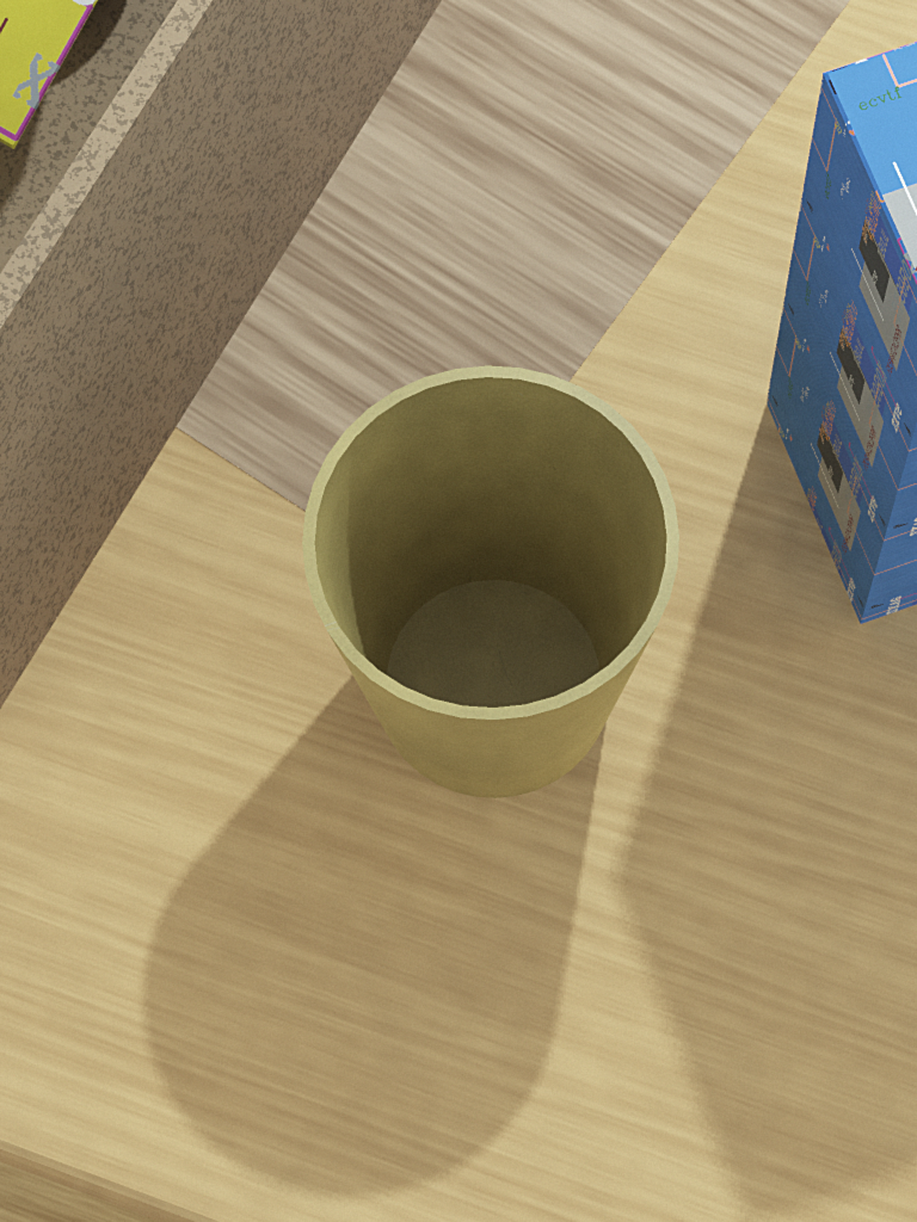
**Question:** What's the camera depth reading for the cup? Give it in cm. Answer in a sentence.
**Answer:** The camera is separated from the cup by 99 cm.

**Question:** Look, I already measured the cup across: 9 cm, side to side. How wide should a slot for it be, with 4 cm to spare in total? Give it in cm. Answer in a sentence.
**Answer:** Going by the figure you gave, it's 13 cm.

